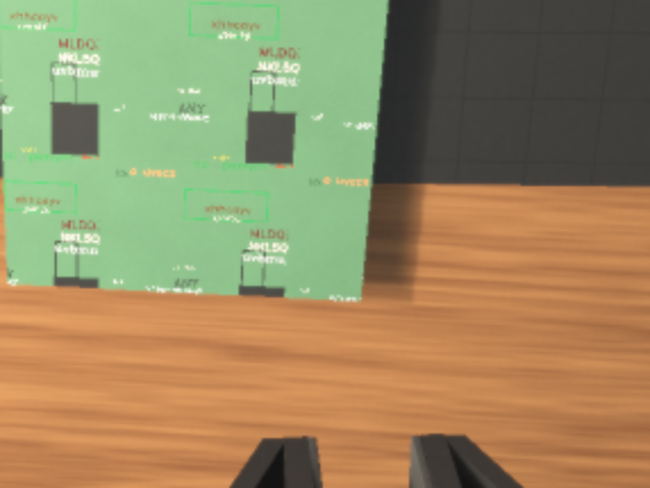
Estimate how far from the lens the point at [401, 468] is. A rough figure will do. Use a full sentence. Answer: The range from the camera to the point at [401, 468] is 49 centimetres.
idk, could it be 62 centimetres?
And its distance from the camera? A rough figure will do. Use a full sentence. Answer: The distance from the camera to the point at [401, 468] is 49 centimetres.
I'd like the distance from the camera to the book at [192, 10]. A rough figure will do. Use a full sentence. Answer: The distance from the camera to the book at [192, 10] is 37 centimetres.
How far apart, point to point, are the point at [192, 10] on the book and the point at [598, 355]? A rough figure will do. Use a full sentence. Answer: In the real scene, the point at [192, 10] on the book and the point at [598, 355] are separated by 21 centimetres, point to point.
